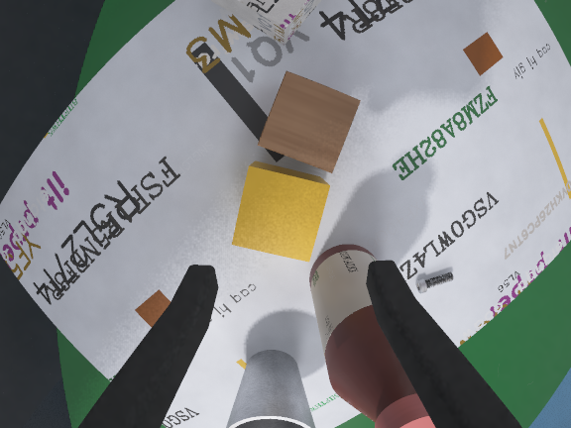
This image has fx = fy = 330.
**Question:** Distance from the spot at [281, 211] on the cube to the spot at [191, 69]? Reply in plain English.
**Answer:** A string stretched from the spot at [281, 211] on the cube to the spot at [191, 69] would measure 0.127 meters.

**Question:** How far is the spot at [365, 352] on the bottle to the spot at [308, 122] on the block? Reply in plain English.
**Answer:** Between the spot at [365, 352] on the bottle and the spot at [308, 122] on the block, the distance is 0.127 meters.

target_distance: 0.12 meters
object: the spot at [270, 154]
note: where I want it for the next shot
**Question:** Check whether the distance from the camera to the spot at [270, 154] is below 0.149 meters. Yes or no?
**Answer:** No

